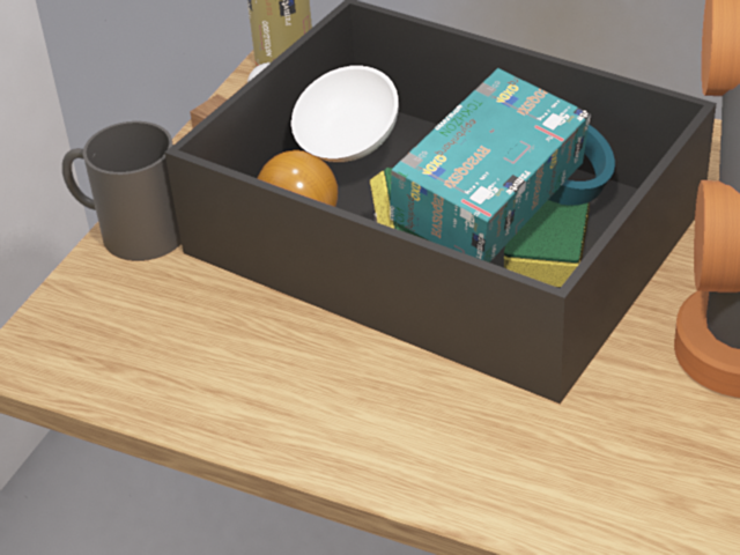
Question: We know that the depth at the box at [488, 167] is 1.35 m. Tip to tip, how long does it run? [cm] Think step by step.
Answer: Distance from the camera = 135.0 cm (your figure)
Opposite edges: (422, 235), (552, 96)
Span in pixels = sqrt((552 - 422)**2 + (235 - 96)**2) = 190 px
Focal length ~ 1480 px
Real span = distance from the camera * span in pixels / focal length = 135.0 * 190 / 1480 = 17.3 cm
